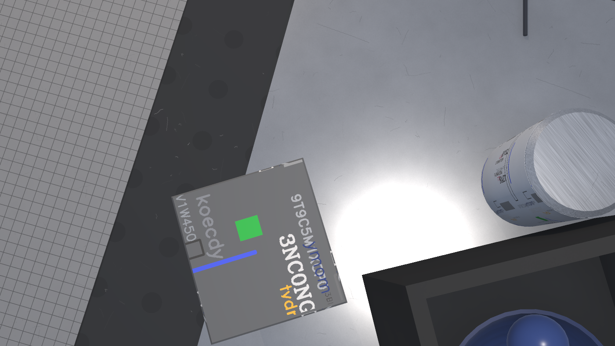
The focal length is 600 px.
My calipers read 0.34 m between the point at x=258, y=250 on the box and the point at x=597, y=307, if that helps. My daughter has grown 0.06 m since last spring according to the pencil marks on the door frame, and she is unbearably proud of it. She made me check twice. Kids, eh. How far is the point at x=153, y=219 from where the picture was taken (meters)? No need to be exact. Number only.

0.5

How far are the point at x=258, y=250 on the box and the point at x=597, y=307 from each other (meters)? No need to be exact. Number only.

0.34

